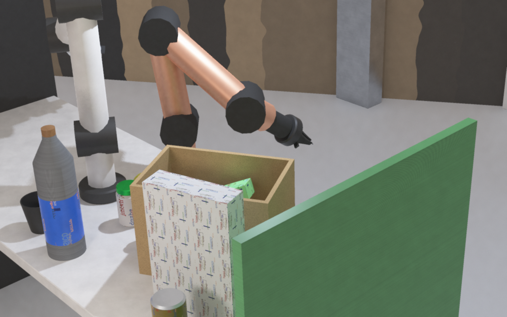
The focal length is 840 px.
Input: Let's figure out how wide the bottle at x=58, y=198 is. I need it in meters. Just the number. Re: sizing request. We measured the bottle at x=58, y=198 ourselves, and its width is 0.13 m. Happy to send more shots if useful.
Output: 0.13
